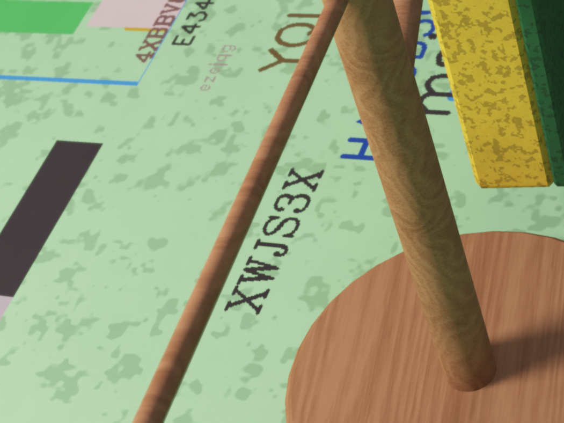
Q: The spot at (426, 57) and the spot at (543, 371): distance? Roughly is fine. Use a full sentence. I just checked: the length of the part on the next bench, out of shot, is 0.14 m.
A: The Euclidean distance from the spot at (426, 57) to the spot at (543, 371) measures 0.19 m.
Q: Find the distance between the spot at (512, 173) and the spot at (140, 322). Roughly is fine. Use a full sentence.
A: The 3D distance between the spot at (512, 173) and the spot at (140, 322) comes to 0.15 m.
